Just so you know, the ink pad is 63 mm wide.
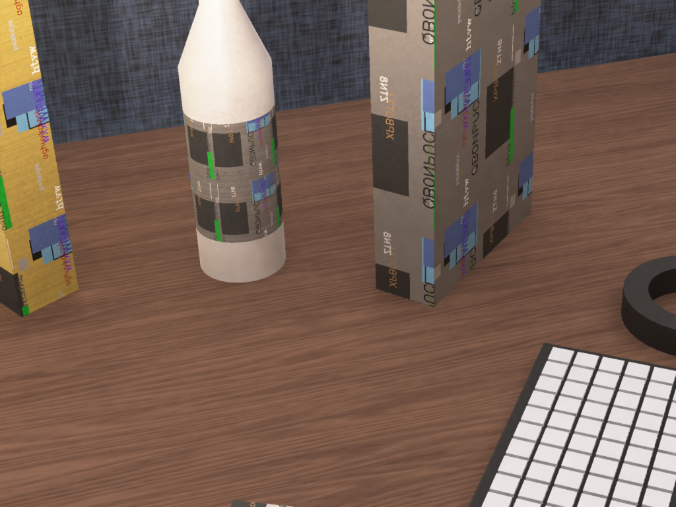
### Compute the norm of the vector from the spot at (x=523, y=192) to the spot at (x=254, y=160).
262 mm.

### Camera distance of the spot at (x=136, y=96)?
1368 mm.

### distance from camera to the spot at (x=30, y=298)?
1033 mm.

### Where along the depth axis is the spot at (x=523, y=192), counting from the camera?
1124 mm.

